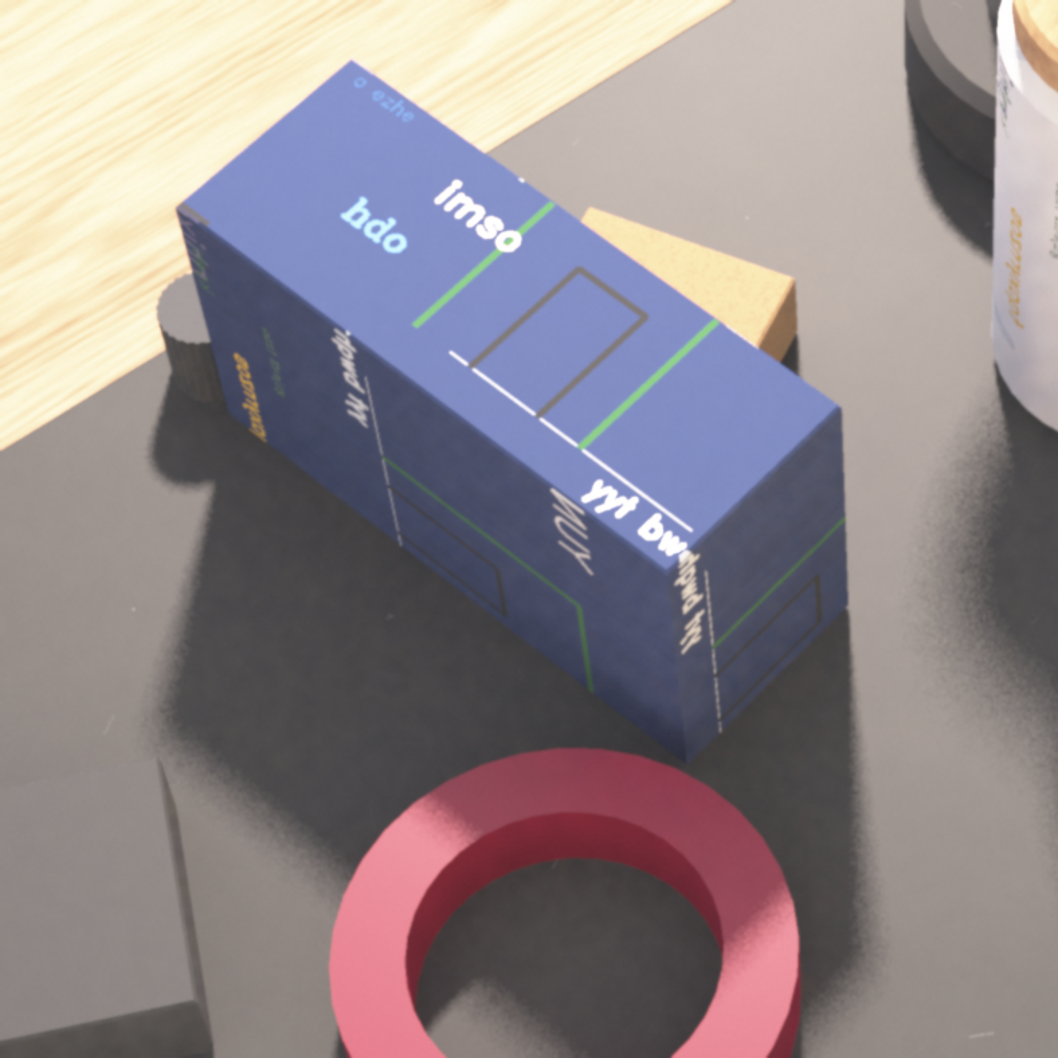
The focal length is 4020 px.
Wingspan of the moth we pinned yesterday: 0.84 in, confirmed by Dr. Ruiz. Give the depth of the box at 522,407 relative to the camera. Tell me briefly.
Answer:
38 in, roughly.
